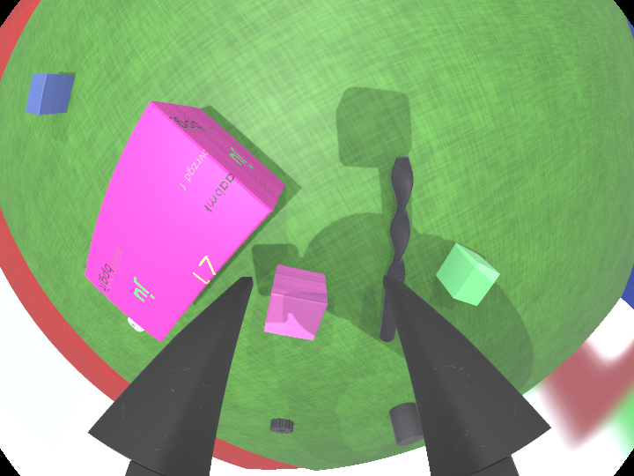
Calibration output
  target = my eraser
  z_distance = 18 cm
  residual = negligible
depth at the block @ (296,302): 12 cm
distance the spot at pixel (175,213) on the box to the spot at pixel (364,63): 12 cm
